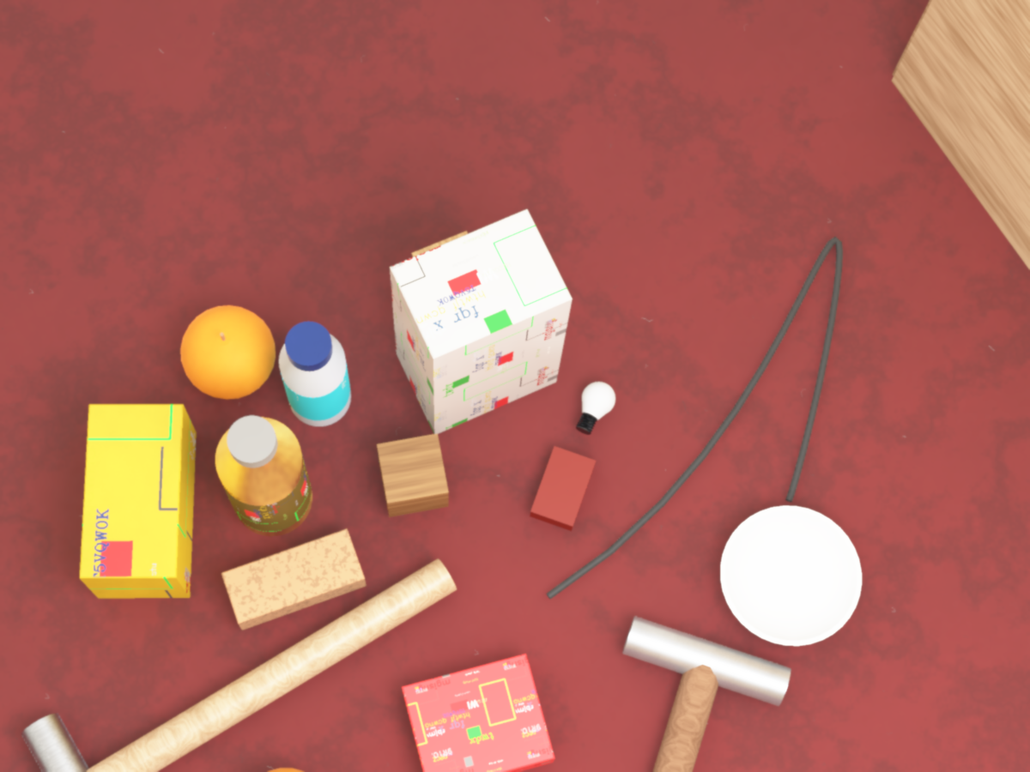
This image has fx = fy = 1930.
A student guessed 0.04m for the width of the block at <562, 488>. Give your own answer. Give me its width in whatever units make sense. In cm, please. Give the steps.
Distance ≈ 133.1 cm
Endpoints: (542, 481), (583, 495)
Size in pixels = √((583 - 542)² + (495 - 481)²) = 43 px
Physical size = distance × size in pixels / focal length = 133.1 × 43 / 1930 = 3.0 cm
